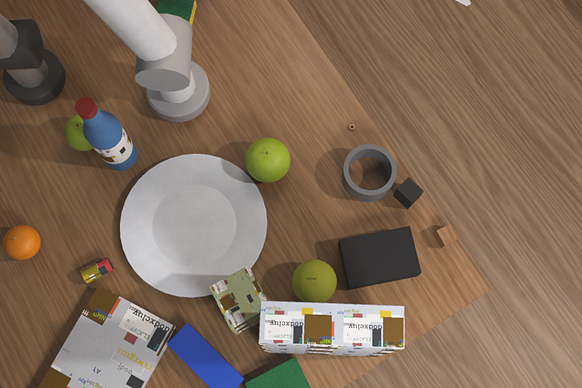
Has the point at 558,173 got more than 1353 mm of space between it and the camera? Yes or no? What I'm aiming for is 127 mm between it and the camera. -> yes
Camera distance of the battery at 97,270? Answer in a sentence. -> The camera sees the battery at 97,270 at a depth of 1180 mm.
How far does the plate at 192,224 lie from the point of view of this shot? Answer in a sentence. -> The plate at 192,224 is at a depth of 1224 mm.
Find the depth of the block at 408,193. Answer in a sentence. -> The range from the camera to the block at 408,193 is 1194 mm.
